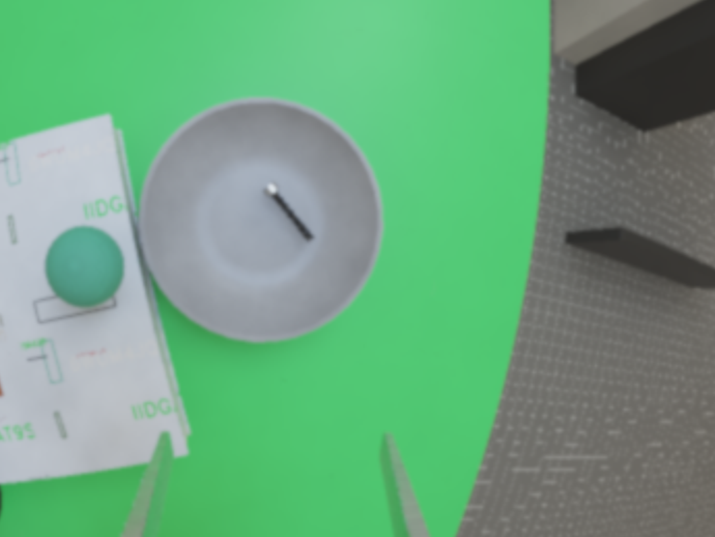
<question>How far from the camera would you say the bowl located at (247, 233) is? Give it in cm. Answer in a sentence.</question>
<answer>The z-distance from the camera to the bowl located at (247, 233) is 27.3 centimetres.</answer>
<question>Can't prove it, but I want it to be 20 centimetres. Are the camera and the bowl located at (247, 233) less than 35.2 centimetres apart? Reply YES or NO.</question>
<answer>YES.</answer>
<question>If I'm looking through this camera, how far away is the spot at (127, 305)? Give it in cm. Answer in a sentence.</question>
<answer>The distance between the lens and the spot at (127, 305) is 22.6 centimetres.</answer>
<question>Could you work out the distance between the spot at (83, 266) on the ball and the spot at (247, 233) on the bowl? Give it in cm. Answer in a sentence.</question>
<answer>The segment joining the spot at (83, 266) on the ball and the spot at (247, 233) on the bowl has a length of 10.5 centimetres.</answer>
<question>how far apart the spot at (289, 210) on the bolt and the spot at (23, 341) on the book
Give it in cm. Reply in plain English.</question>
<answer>Straight-line distance, the spot at (289, 210) on the bolt to the spot at (23, 341) on the book: 16.7 centimetres.</answer>
